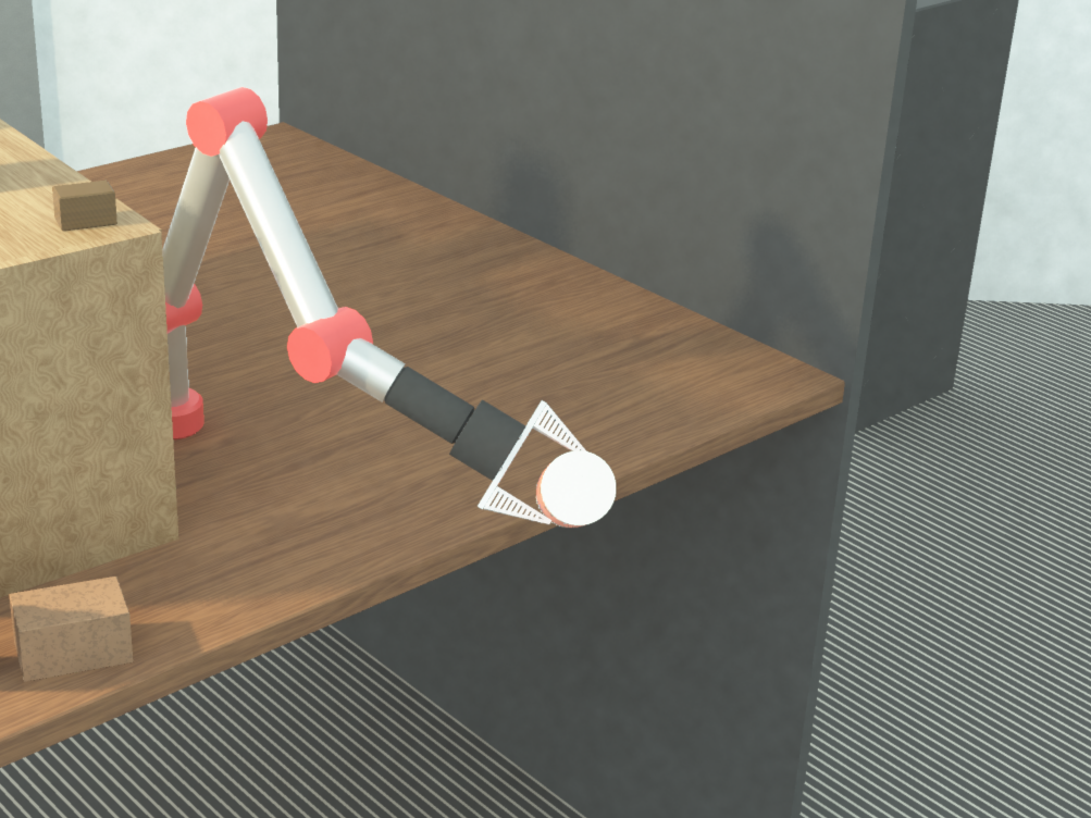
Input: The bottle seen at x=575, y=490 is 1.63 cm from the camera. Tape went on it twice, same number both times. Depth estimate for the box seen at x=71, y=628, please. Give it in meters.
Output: 1.62 m
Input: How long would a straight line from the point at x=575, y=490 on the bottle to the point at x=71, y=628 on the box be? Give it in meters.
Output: 0.46 m
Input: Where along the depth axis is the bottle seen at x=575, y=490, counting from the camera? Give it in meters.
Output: It looks closer to 1.63 m, so I'd double-check that 1.63 cm.
